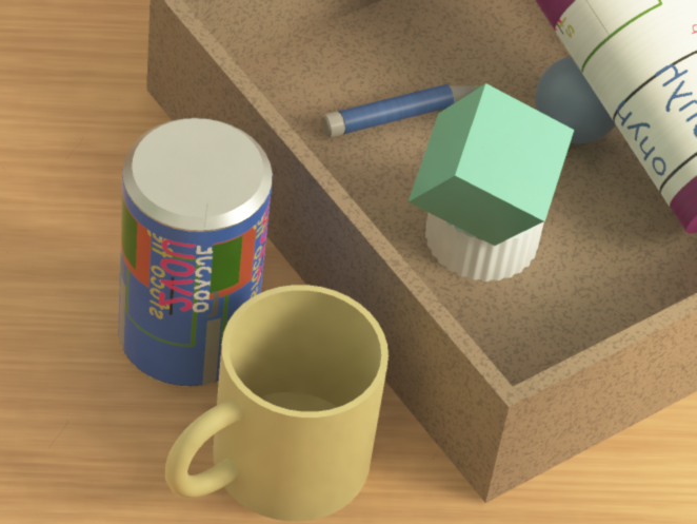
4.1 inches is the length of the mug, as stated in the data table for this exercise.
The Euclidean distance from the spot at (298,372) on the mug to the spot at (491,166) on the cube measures 5 inches.
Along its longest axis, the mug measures 4.1 inches.
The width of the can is 2.5 inches.
